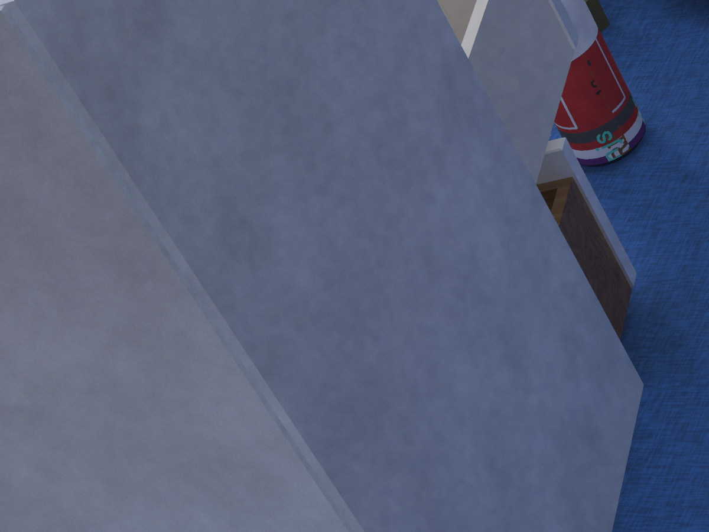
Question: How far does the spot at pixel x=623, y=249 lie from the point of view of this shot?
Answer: 140.5 cm

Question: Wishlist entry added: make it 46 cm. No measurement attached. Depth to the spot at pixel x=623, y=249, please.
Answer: 140.5 cm

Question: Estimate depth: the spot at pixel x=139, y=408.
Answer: 100.7 cm

